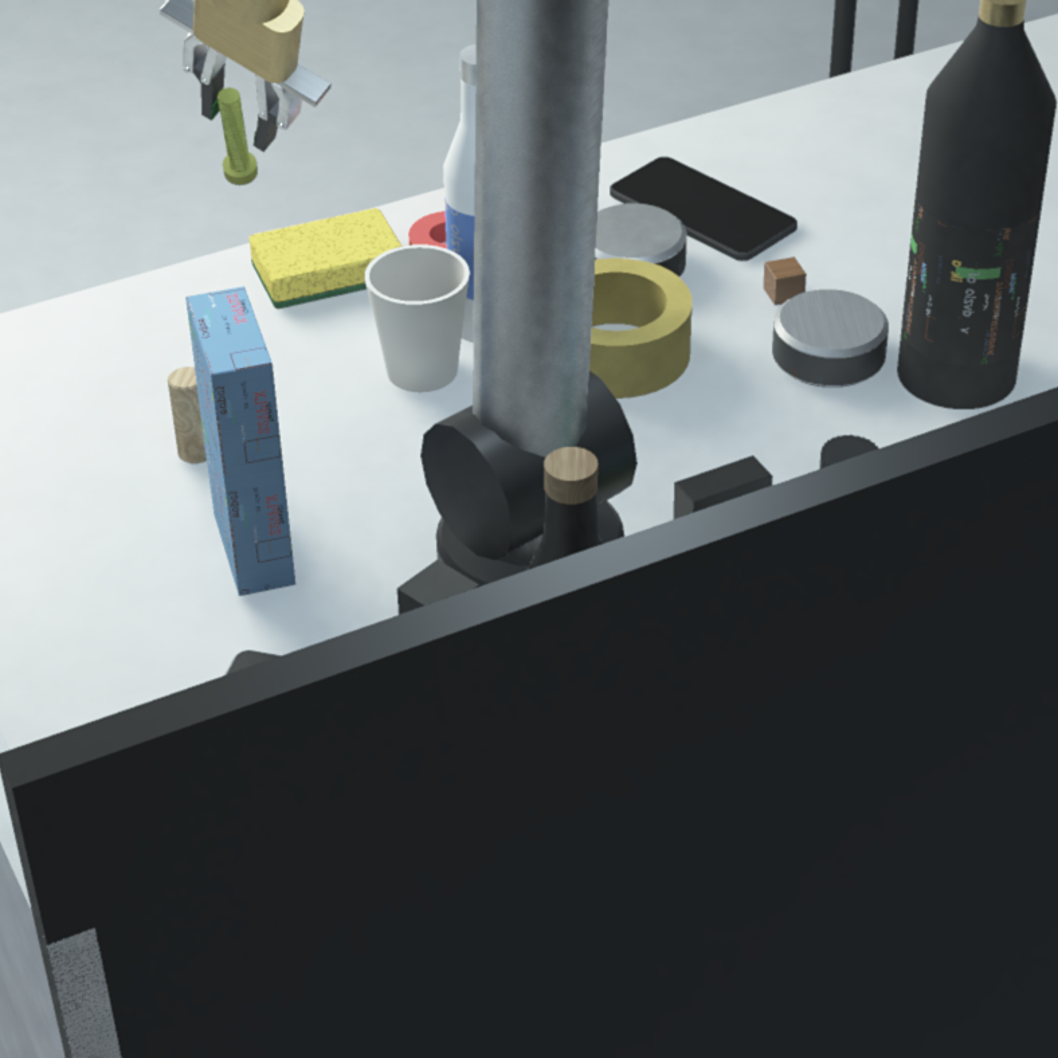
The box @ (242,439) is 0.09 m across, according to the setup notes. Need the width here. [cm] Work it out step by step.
True size = 9.0 cm (as stated)
No estimate is needed, so the answer is 9.0 cm.
